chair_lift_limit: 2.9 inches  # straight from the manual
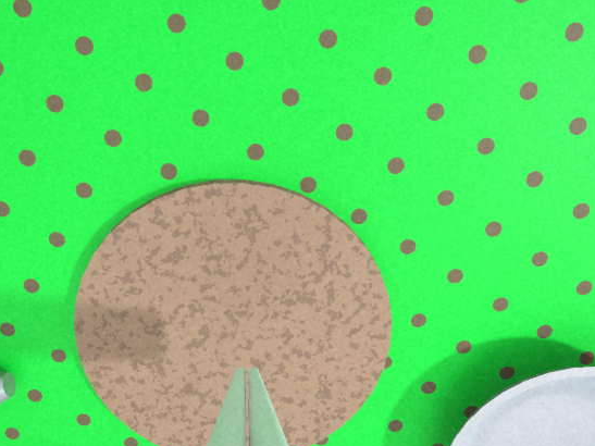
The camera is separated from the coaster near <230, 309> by 7.1 inches.
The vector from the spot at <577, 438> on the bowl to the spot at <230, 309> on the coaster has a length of 4.9 inches.
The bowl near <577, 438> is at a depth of 8 inches.
